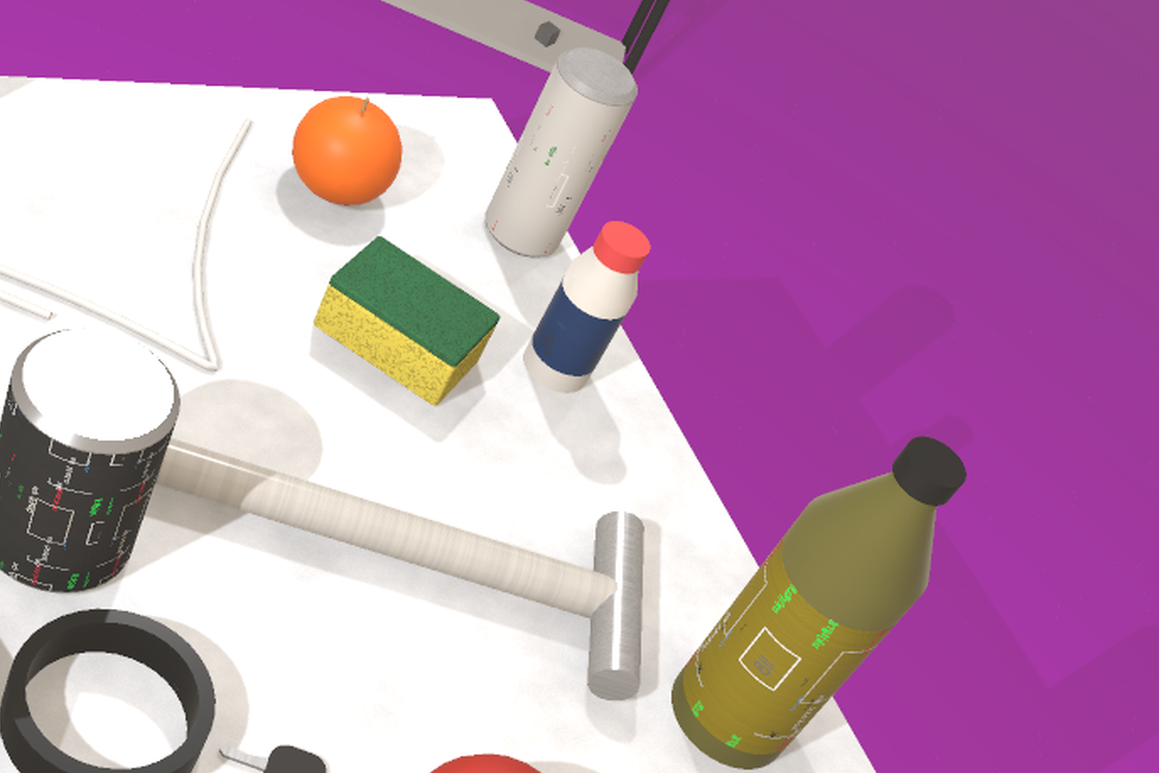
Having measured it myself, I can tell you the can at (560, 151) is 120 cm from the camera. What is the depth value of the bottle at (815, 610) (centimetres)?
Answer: The depth is 91.7 cm.
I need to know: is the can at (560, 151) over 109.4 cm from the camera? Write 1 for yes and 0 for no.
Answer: 1
